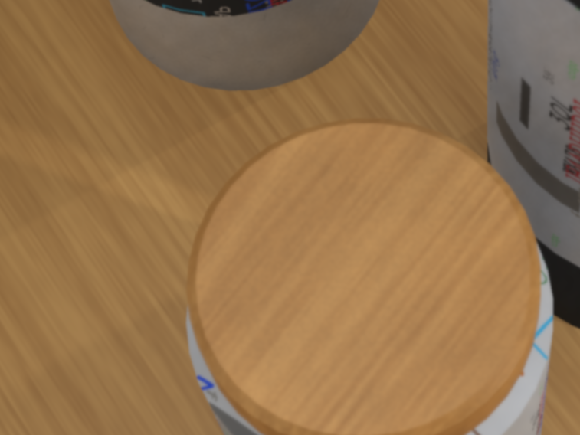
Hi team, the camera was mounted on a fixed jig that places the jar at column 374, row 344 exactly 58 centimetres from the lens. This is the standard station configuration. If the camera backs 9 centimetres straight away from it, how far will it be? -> 67 centimetres.
